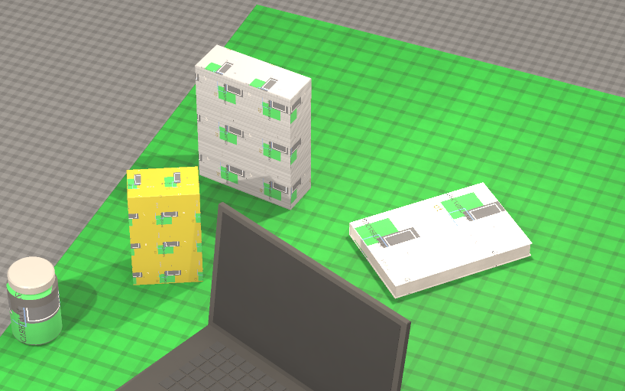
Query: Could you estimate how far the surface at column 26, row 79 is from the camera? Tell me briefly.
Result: Approximately 473 cm.
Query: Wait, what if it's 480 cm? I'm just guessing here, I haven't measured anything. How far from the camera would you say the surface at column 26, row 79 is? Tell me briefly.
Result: Roughly 473 cm from the viewpoint.
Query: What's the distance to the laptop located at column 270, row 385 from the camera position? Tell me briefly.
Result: Depth: 284 cm.
